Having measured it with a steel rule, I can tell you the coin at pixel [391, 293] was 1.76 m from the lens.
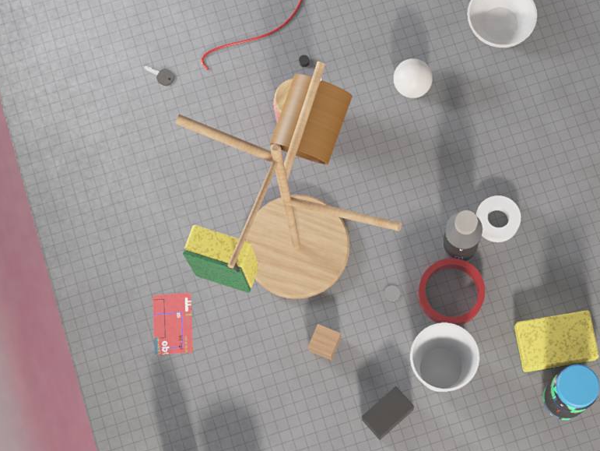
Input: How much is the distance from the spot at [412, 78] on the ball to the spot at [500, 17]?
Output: I get 0.19 m.
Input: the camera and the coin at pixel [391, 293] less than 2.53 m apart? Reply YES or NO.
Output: YES
